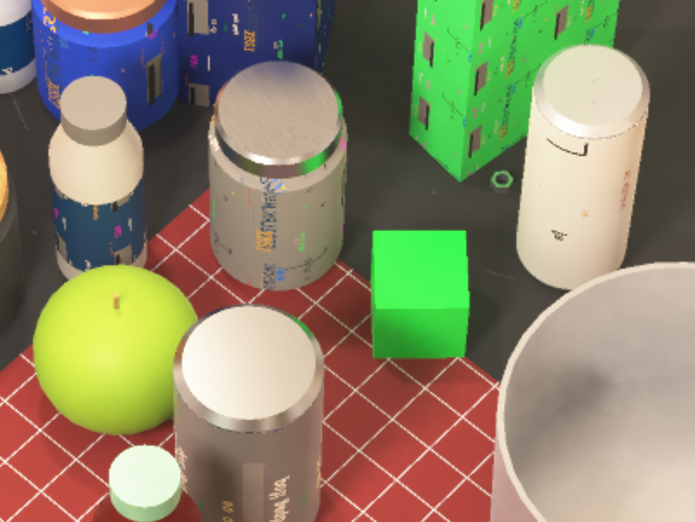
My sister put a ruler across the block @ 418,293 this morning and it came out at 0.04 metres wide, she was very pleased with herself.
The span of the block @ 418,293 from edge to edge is 0.04 metres.
